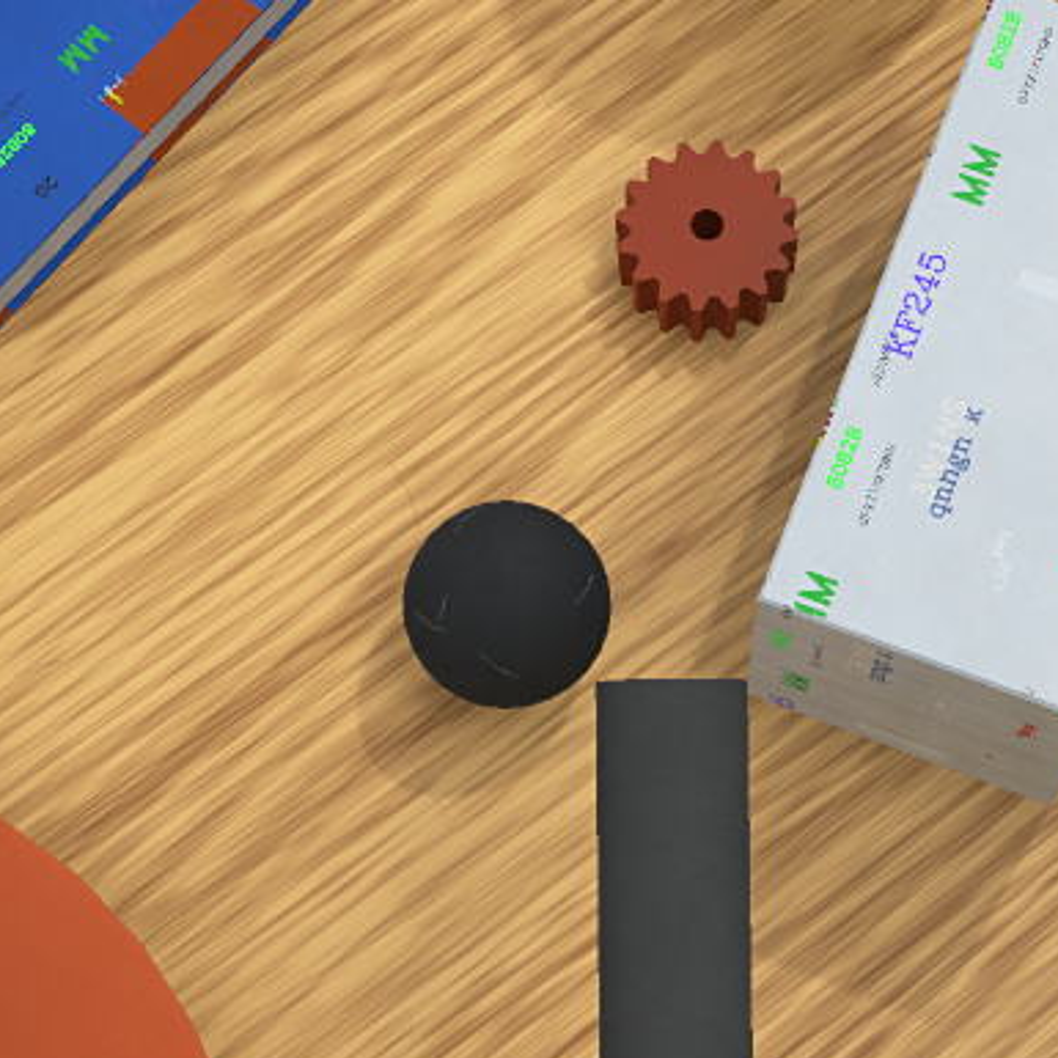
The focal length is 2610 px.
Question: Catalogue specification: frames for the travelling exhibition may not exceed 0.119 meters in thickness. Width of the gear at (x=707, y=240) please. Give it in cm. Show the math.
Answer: Distance from the camera ≈ 51.9 cm
Endpoints: (620, 249), (798, 234)
Size in the image = √((798 - 620)² + (249 - 234)²) = 179 px
Actual size = distance from the camera · size in the image / focal length = 51.9 · 179 / 2610 = 3.6 cm
